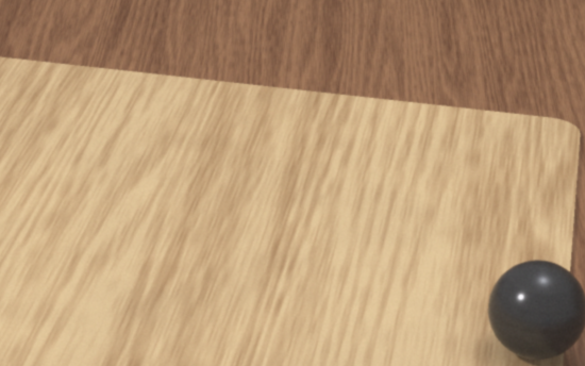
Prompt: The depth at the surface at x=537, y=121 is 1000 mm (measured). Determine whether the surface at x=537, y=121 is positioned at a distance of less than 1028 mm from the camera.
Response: yes

